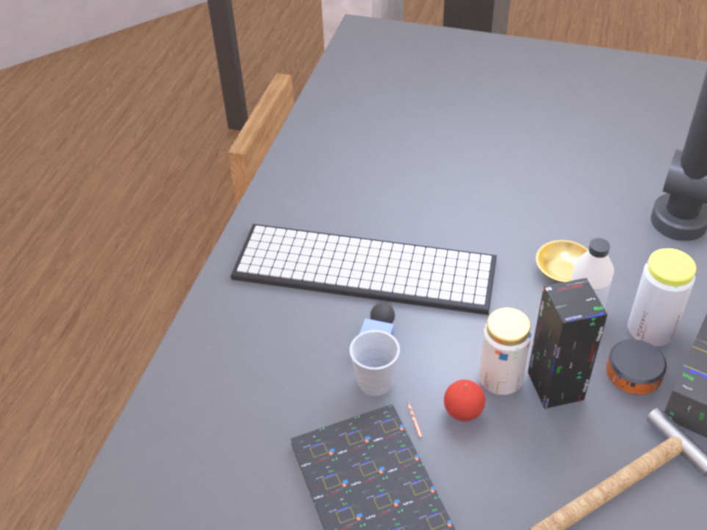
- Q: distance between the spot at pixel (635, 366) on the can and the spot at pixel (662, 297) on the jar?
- 11.1 cm
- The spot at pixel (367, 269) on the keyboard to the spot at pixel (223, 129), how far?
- 176.4 cm
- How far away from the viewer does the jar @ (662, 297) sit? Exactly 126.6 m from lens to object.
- I think there's been a mix-up: it looks like 126.6 cm, not 126.6 m.
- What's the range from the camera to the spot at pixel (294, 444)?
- 123.2 cm
